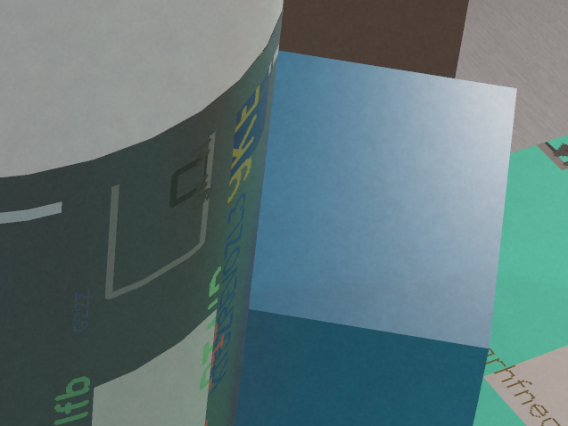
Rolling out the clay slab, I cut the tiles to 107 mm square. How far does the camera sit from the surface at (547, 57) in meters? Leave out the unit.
2.034
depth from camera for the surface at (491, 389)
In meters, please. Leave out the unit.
0.422
